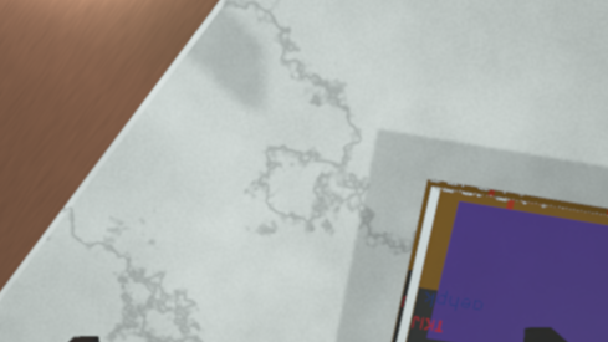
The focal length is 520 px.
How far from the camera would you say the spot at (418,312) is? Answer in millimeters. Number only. 151
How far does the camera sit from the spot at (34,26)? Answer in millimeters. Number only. 932
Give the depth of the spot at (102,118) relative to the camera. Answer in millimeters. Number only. 962
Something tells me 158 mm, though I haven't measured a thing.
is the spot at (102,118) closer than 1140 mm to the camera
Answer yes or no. yes
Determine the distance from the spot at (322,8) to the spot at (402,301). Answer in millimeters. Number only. 93
